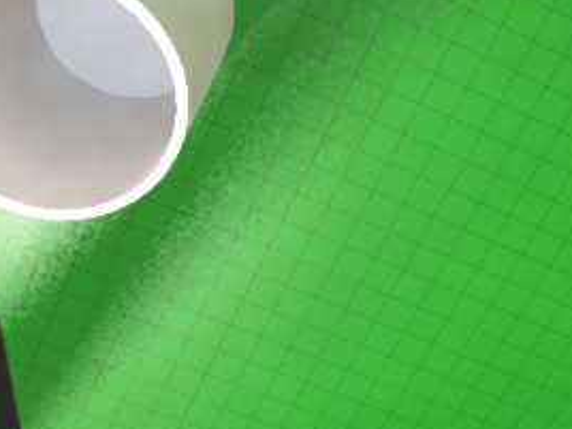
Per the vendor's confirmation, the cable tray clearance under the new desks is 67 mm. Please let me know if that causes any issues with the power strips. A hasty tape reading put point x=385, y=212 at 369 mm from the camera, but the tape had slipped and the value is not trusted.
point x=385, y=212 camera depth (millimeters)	361
